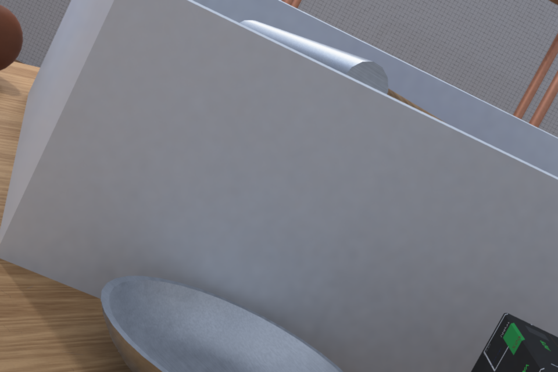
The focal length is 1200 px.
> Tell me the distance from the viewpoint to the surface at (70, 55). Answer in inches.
20.9 inches
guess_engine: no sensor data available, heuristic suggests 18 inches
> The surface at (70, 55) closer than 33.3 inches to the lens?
yes
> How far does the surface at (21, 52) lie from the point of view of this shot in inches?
167.1 inches
